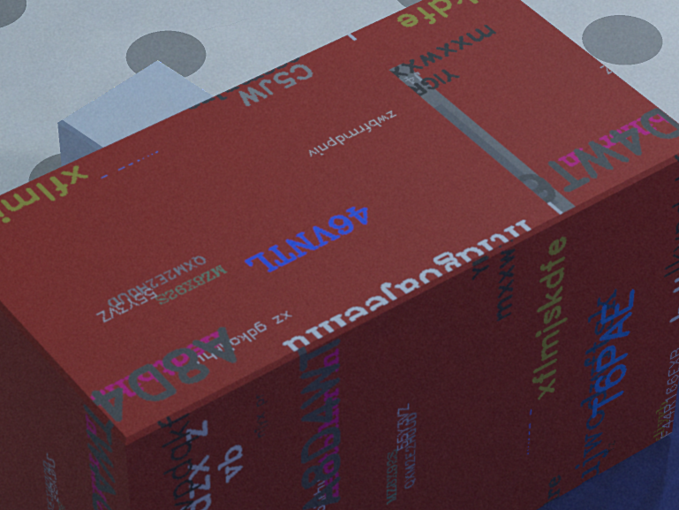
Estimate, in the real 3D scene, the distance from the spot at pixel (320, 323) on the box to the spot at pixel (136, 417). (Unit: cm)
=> About 3.8 centimetres.
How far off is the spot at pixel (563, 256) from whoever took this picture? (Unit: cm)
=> About 49.1 centimetres.
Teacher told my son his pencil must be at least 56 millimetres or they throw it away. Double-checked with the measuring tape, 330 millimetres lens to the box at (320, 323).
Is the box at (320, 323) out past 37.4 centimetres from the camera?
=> No.
